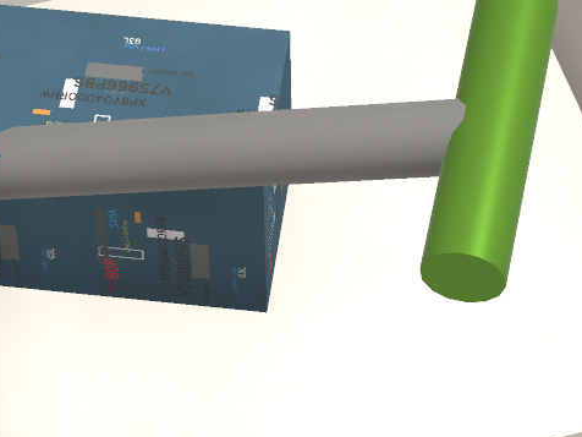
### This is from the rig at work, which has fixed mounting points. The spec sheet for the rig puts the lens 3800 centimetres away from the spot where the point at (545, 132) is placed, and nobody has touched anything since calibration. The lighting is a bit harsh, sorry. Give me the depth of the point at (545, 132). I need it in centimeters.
It looks closer to 110.3 centimetres, so I'd double-check that 3800 centimetres.

